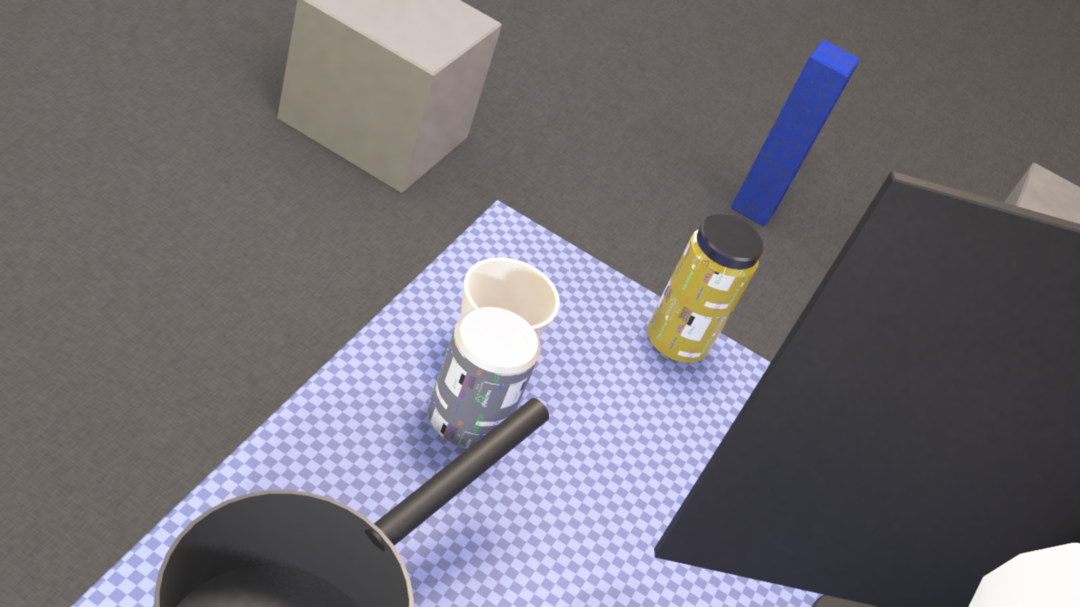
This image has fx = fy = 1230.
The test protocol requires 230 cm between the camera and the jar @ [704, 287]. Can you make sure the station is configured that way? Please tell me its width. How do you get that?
Depth ≈ 116.0 cm
Opposite edges: (674, 271), (734, 305)
Apparent span = sqrt((734 - 674)^2 + (305 - 271)^2) = 69 px
Real span = depth * apparent span / focal length = 116.0 * 69 / 1230 = 6.5 cm
